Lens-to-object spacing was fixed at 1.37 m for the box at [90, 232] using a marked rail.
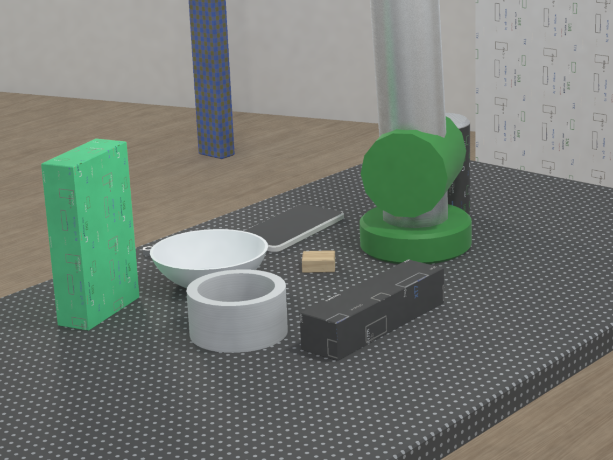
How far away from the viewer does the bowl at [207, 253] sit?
1.54 m.
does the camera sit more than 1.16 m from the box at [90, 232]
Yes.
